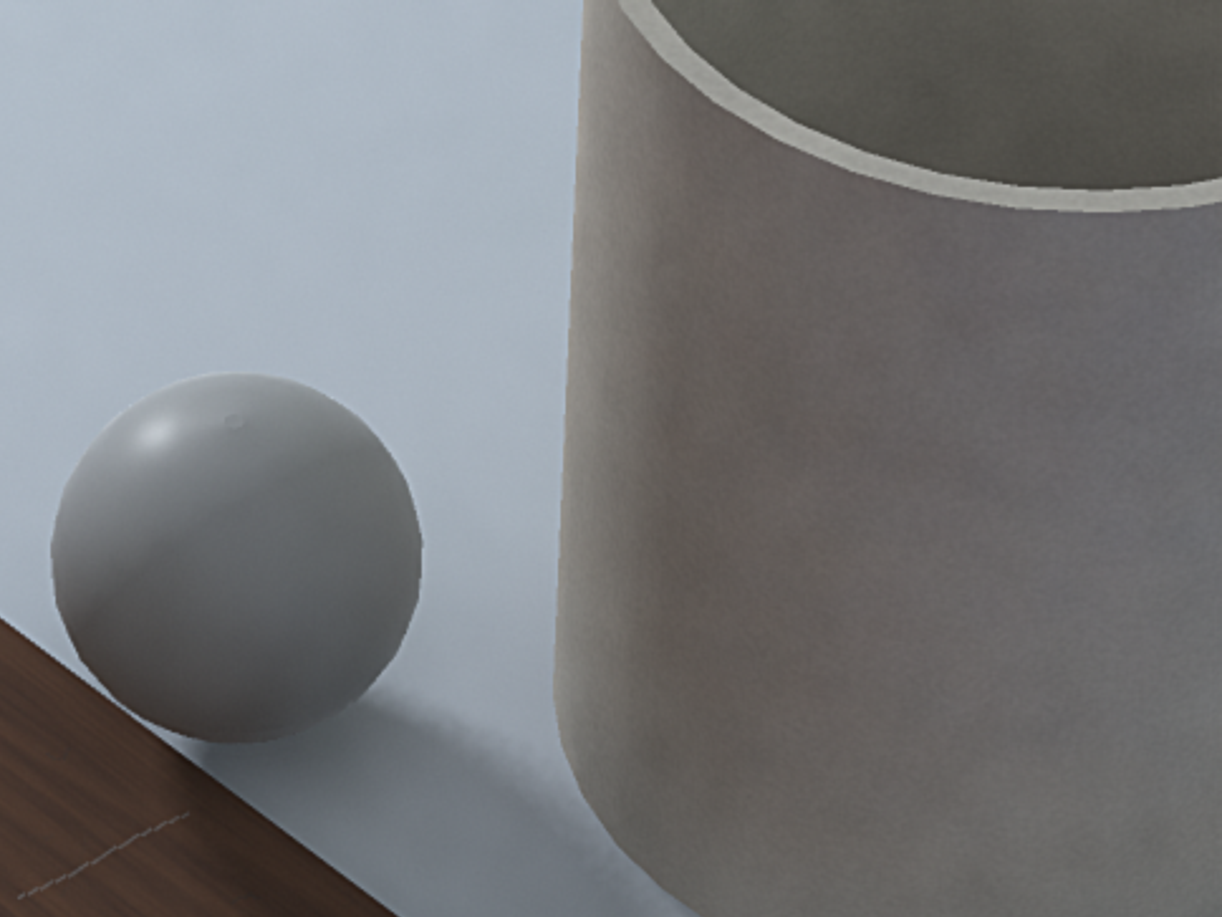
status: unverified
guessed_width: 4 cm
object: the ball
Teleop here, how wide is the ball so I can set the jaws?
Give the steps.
Distance from the camera ≈ 56.3 cm
Edges: (51, 558), (420, 558)
Size in the image = 420 - 51 = 369 px
Focal length ≈ 5330 px
True size = distance from the camera · size in the image / focal length = 56.3 · 369 / 5330 = 3.9 cm
